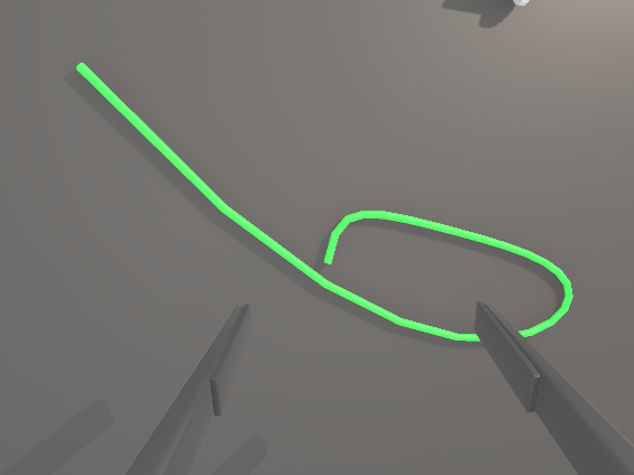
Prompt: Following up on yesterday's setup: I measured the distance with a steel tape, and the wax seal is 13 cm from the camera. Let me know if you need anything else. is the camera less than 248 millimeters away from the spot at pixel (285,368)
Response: Yes

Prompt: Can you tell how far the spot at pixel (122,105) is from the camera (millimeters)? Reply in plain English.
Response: Its depth is about 148 millimeters.

